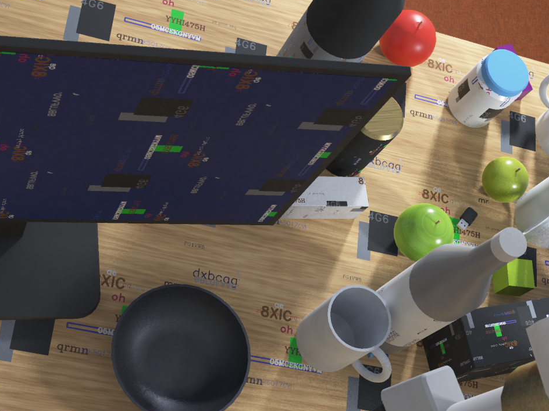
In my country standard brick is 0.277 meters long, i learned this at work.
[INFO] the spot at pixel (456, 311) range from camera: 1.07 meters
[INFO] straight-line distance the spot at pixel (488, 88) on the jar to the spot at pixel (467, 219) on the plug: 0.169 meters
